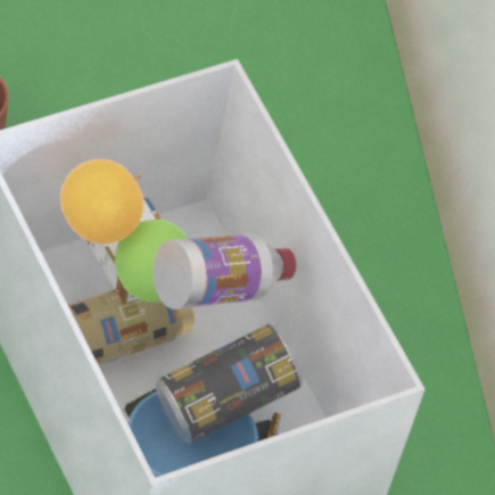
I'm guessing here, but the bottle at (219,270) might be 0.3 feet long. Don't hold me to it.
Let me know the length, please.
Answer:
Roughly 0.4 feet.
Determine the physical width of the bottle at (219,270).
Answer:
I'd estimate 0.2 feet.
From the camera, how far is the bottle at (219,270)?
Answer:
Around 8 feet.
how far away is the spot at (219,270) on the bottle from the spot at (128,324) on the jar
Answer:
The distance is about 0.5 feet.
